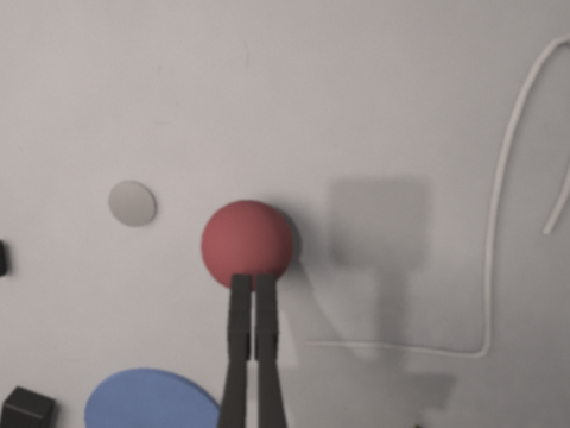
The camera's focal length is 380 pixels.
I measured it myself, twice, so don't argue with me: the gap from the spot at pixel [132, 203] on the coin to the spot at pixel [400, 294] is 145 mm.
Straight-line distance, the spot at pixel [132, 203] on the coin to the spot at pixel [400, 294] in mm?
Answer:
145
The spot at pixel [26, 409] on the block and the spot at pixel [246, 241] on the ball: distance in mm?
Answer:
194
